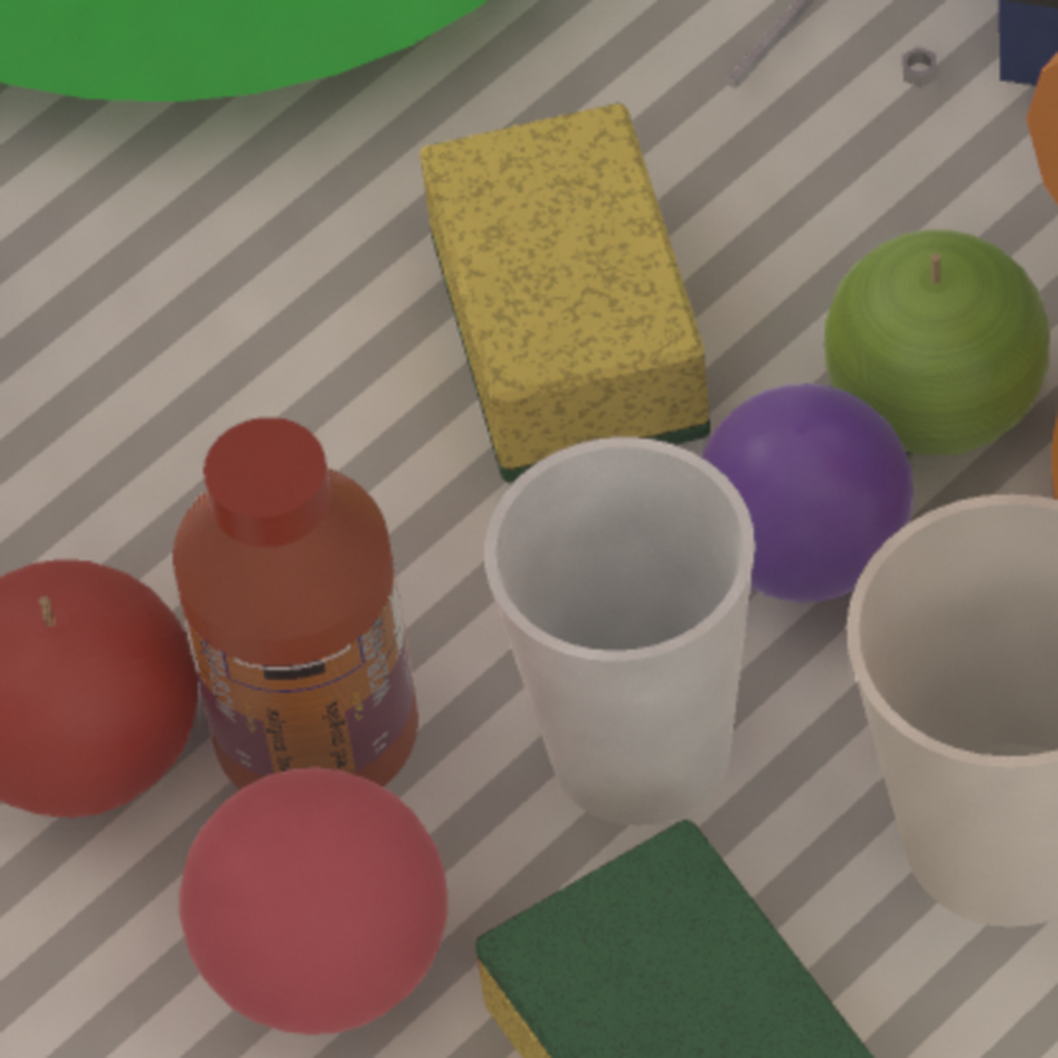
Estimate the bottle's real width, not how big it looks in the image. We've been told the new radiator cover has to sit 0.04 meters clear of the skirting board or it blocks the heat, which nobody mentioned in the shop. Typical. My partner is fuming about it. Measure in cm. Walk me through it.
Depth ≈ 142.5 cm
Edges: (185, 624), (398, 589)
Size in the image = √((398 − 185)² + (624 − 589)²) = 216 px
Focal length ≈ 5700 px
Physical size = depth × size in the image / focal length = 142.5 × 216 / 5700 = 5.4 cm
